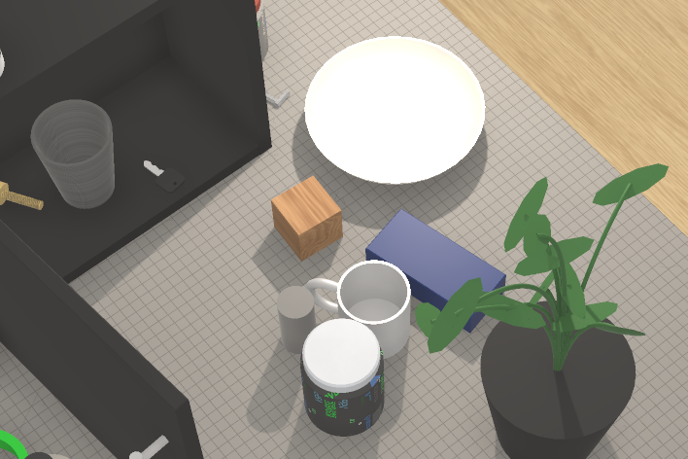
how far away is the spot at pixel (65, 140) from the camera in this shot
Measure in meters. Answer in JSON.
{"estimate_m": 1.69}
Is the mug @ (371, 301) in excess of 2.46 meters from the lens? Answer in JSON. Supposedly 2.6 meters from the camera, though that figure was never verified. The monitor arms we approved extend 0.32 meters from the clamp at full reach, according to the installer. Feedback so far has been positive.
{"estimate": false}
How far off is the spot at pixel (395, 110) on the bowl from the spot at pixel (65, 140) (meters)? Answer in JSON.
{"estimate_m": 0.35}
